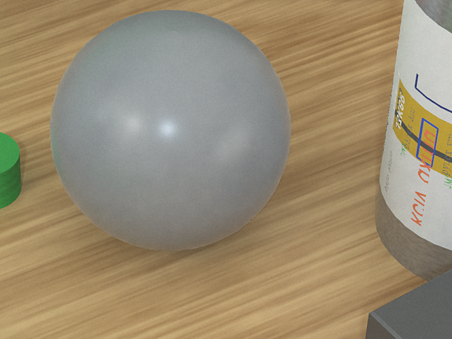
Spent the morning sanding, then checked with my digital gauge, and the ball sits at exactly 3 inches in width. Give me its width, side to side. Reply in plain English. The width of the ball is 3 inches.
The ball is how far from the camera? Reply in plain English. The ball sits 20 inches from the camera.
